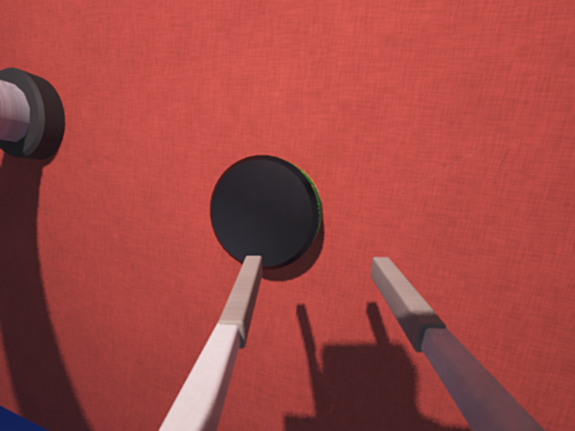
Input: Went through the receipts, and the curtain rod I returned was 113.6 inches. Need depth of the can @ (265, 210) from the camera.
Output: 6.2 inches
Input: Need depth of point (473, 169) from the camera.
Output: 6 inches
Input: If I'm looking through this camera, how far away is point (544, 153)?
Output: 5.6 inches
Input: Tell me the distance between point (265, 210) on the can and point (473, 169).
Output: 5.8 inches
